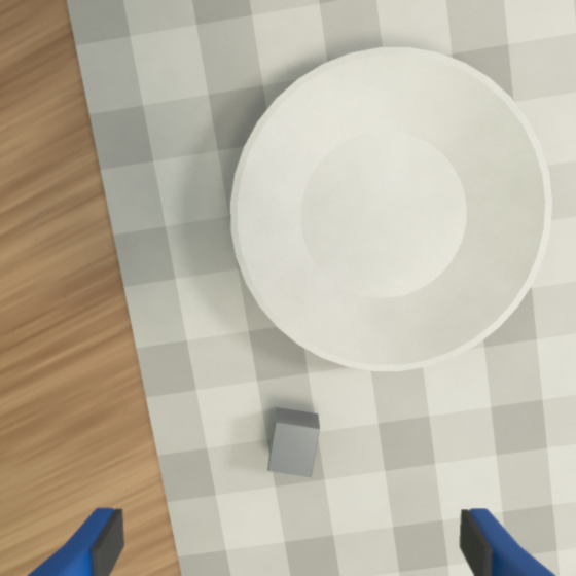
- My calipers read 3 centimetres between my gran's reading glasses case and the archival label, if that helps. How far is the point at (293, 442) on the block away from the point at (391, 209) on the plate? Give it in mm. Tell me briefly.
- Around 120 millimetres, point to point.
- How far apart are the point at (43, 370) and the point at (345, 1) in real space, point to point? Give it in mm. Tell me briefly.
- Somewhere around 231 millimetres.
